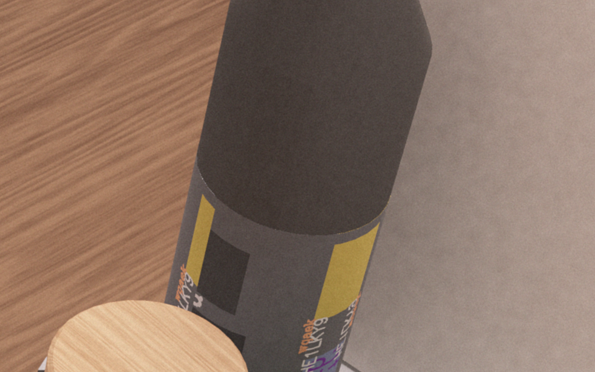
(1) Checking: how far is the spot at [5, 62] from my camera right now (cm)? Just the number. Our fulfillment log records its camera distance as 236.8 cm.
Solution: 236.8
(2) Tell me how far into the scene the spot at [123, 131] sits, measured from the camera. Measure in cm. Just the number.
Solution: 231.4
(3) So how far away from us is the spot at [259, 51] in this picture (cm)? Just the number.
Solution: 82.3
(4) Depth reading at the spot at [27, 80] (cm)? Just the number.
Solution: 235
